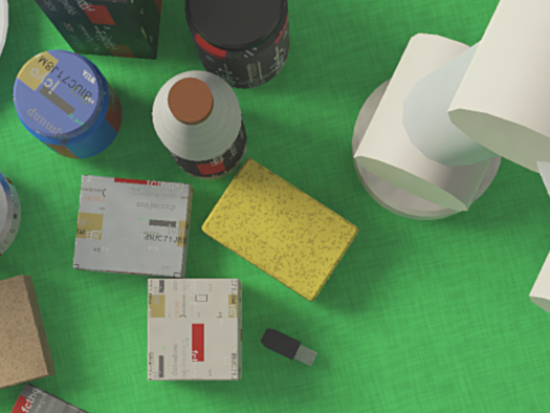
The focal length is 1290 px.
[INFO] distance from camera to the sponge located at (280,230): 985 mm
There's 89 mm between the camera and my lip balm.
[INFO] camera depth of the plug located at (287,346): 997 mm
